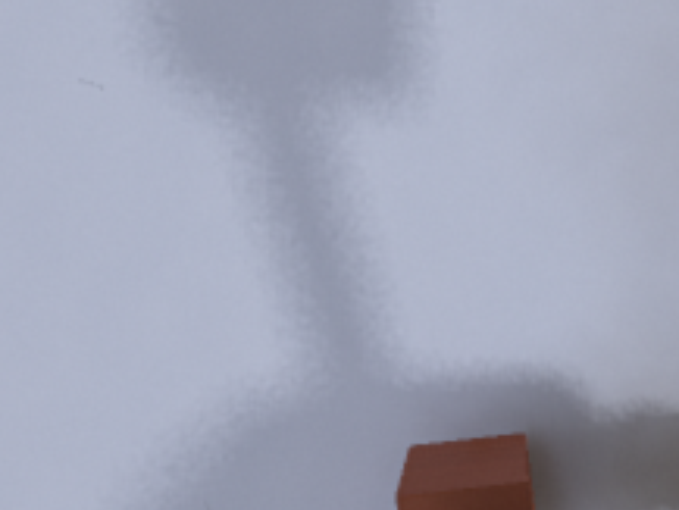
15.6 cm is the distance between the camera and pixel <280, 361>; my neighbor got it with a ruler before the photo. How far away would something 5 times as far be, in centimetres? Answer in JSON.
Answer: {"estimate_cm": 78}
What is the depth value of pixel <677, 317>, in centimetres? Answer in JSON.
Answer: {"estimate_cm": 14}
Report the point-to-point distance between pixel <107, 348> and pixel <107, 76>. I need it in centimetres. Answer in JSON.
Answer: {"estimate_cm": 4.5}
